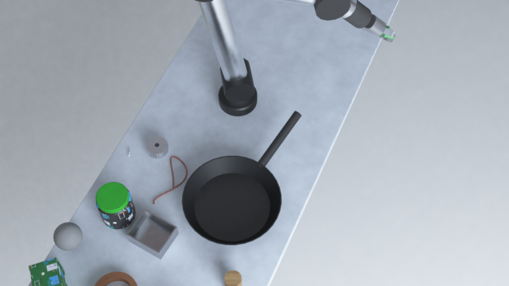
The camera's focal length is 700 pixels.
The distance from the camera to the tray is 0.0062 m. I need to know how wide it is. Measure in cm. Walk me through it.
0.0062 m can't be right, so I'll go by the picture.
Depth ≈ 165.4 cm
Edge pixels: (134, 223), (171, 244)
Size in pixels = √((171 − 134)² + (244 − 223)²) = 43 px
Real size = depth × size in pixels ÷ focal length = 165.4 × 43 ÷ 700 = 10.2 cm
